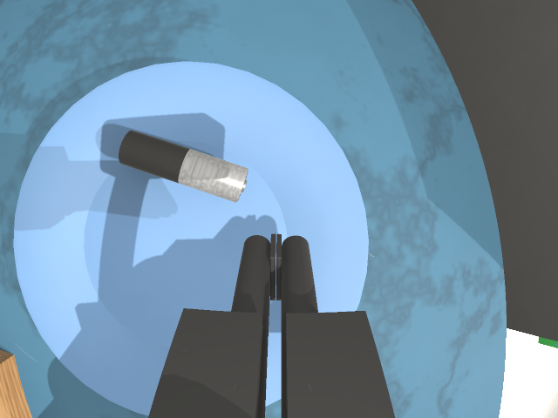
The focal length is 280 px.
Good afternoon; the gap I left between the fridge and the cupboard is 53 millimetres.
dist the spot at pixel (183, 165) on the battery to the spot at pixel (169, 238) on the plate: 42 millimetres
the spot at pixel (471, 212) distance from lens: 199 millimetres
